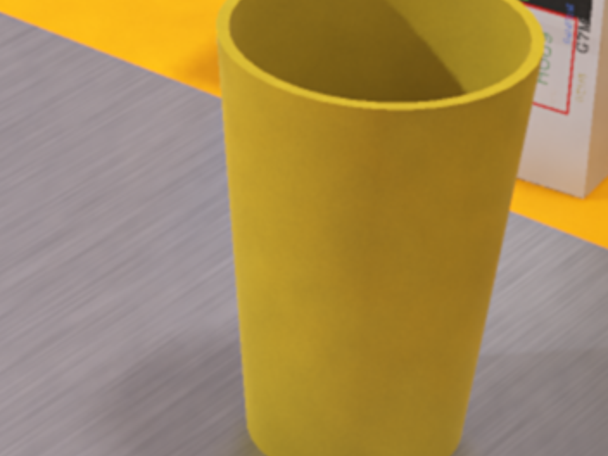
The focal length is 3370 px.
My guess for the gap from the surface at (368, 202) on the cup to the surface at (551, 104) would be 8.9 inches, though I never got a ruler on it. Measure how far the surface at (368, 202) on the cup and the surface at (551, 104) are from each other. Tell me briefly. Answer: 7.1 inches or so.
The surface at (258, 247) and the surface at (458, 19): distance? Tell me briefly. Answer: 3 inches or so.
